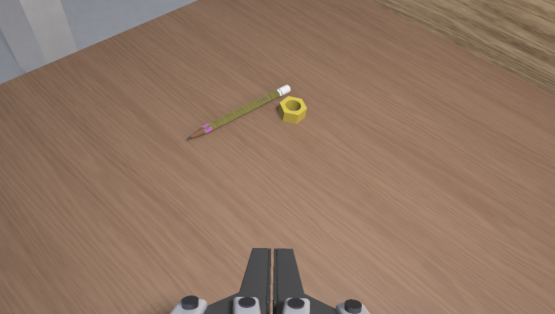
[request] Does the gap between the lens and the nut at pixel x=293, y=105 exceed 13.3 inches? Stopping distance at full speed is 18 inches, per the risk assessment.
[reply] yes
